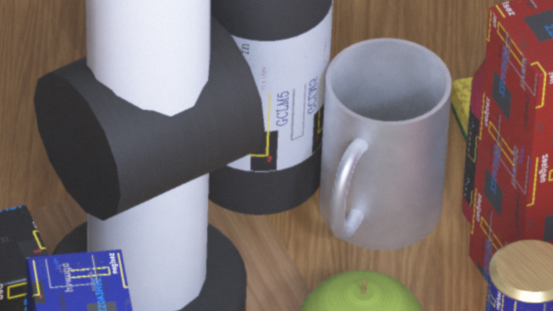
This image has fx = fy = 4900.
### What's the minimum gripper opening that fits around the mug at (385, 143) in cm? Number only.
8

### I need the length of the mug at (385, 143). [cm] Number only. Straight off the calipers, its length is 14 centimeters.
14

